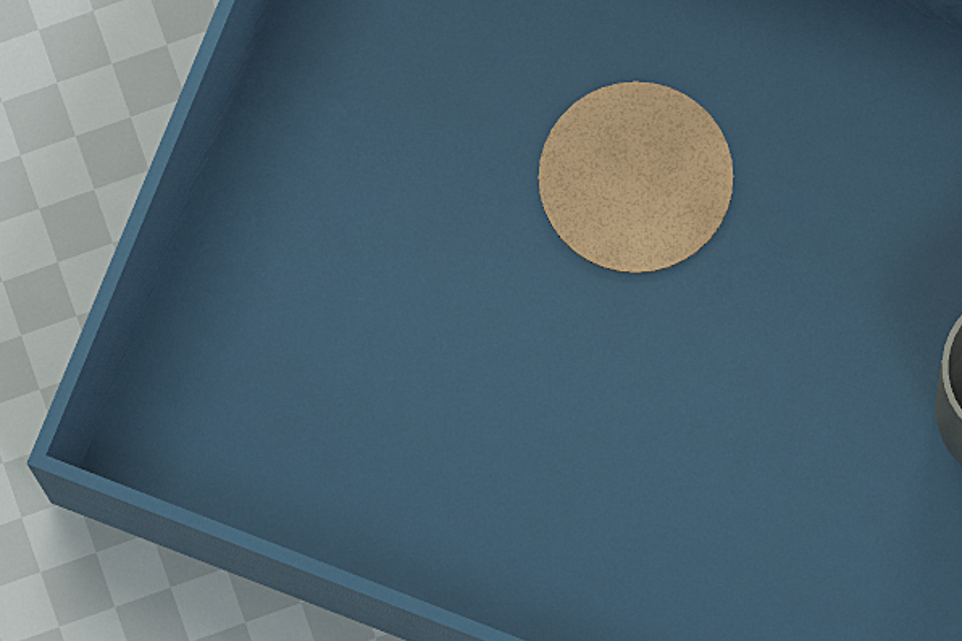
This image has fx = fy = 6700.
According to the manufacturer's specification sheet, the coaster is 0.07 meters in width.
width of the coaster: 0.07 meters.
